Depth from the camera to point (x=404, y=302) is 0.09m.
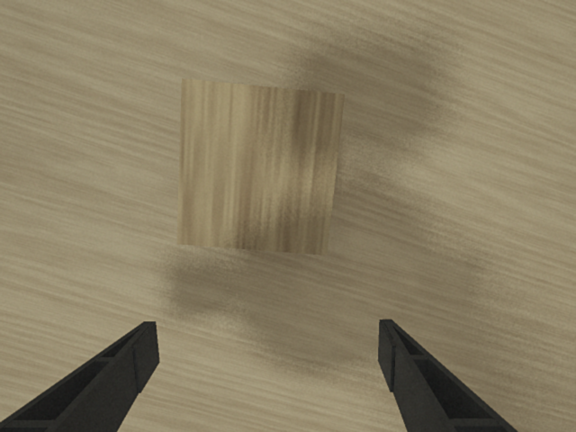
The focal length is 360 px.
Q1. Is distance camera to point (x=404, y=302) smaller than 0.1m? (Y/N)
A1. Y

